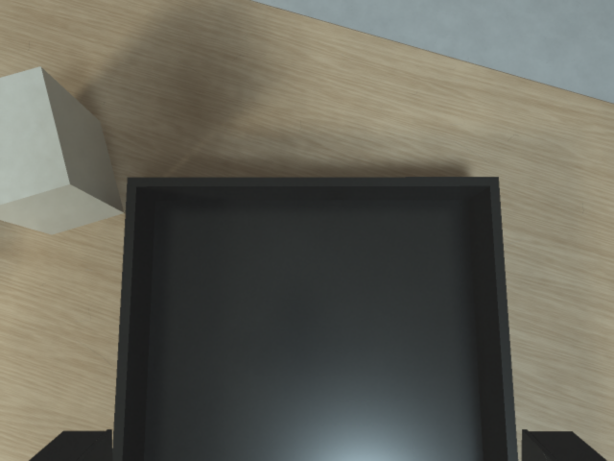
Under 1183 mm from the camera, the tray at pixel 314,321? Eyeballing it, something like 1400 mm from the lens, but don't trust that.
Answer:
yes
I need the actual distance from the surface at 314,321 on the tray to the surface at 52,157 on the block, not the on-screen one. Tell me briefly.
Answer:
Around 188 mm.
